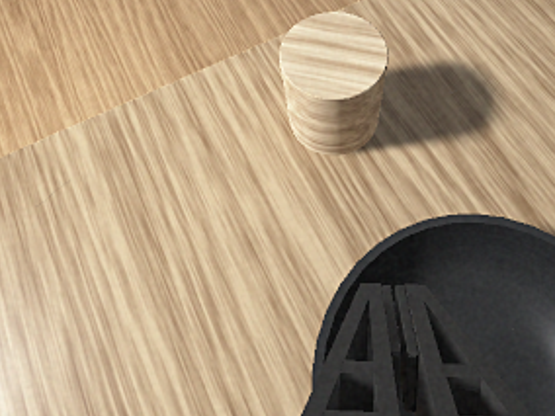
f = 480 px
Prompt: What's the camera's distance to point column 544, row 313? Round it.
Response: ~17 centimetres

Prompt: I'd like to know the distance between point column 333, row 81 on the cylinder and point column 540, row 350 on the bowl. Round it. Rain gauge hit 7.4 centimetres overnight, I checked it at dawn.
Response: ~12 centimetres

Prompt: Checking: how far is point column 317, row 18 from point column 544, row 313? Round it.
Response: ~13 centimetres

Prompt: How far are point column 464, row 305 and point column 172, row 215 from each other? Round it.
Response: ~12 centimetres

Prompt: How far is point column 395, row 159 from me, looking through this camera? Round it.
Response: ~20 centimetres

